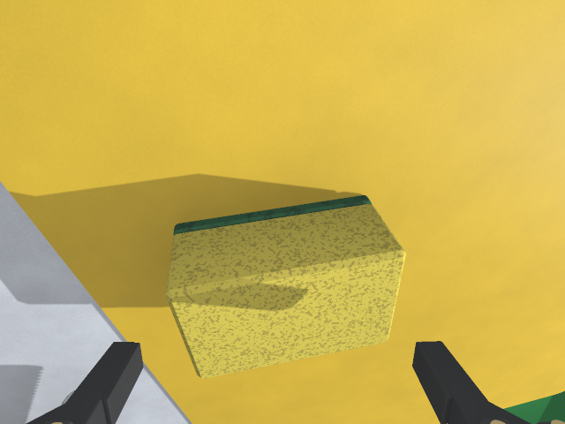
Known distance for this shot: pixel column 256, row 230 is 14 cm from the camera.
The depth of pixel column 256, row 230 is 14 cm.
